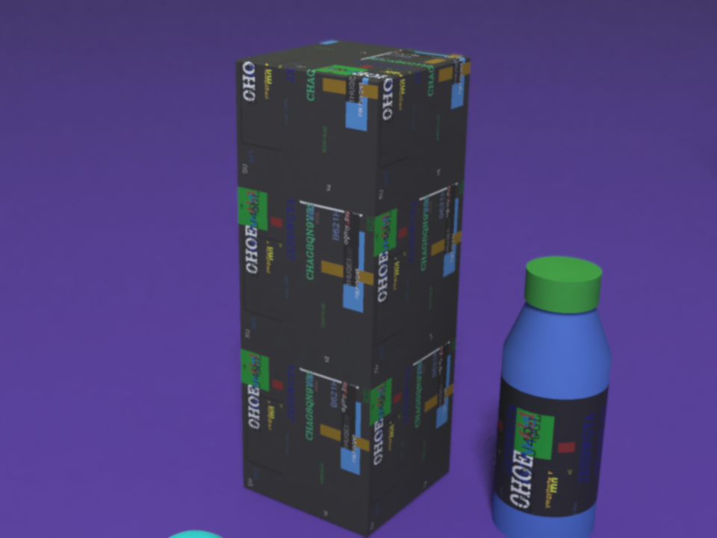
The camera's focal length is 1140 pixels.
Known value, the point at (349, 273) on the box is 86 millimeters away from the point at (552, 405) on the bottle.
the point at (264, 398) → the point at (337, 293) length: 62 millimeters
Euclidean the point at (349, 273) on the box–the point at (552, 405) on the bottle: 86 millimeters
